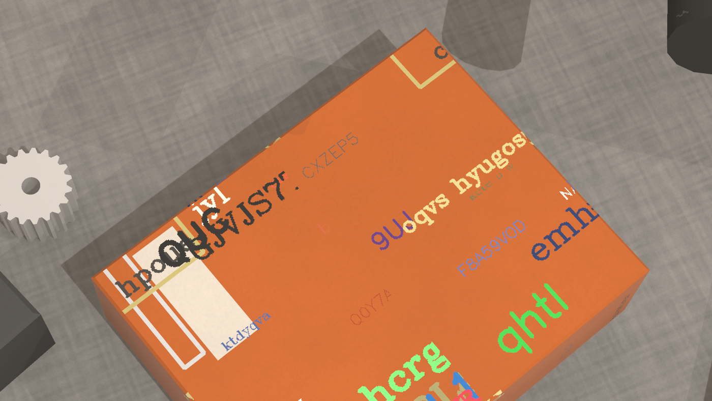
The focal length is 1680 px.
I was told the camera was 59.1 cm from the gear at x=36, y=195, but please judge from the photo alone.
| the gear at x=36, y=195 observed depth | 48.4 cm. |
